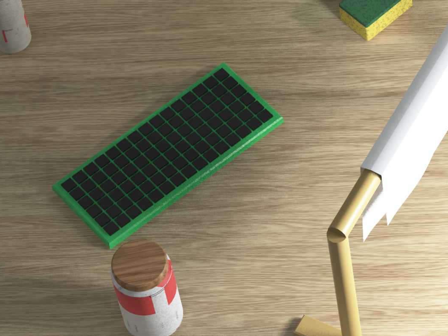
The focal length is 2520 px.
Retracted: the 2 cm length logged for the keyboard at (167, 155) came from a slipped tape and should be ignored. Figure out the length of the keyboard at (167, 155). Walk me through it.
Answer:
Distance ≈ 342.1 cm
Edge pixels: (80, 218), (253, 90)
Apparent size = sqrt((253 - 80)^2 + (218 - 90)^2) = 215 px
Actual size = distance * apparent size / focal length = 342.1 * 215 / 2520 = 29.2 cm
